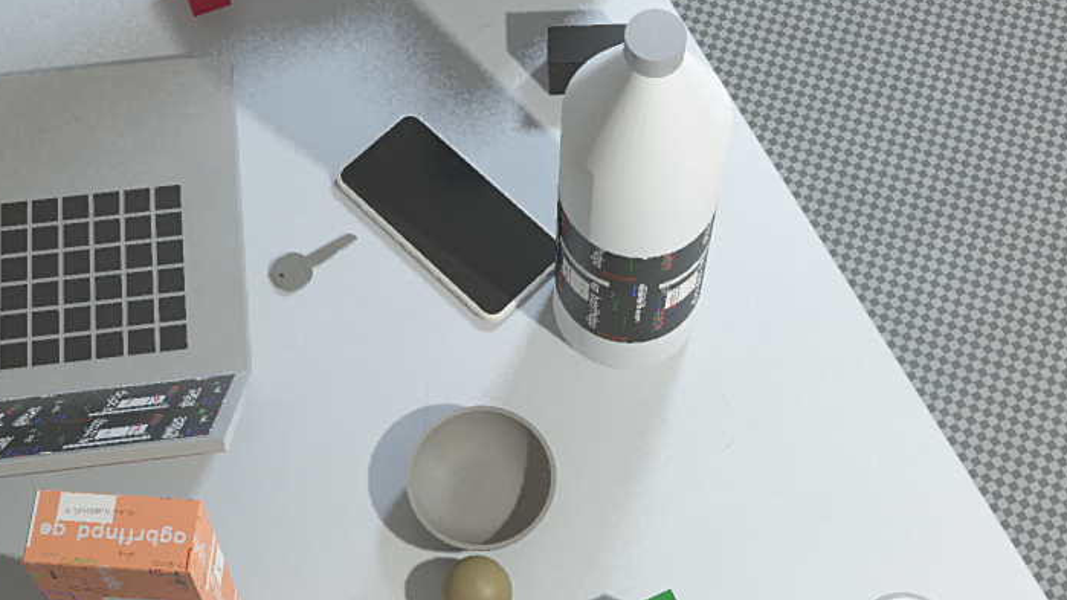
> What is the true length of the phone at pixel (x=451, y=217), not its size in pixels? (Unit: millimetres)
Roughly 143 millimetres.
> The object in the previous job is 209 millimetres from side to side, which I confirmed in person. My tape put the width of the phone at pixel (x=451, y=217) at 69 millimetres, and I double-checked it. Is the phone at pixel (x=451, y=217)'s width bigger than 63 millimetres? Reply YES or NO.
YES.
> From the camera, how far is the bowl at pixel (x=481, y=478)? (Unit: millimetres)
The depth is 1200 millimetres.
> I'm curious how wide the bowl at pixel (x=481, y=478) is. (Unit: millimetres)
86 millimetres
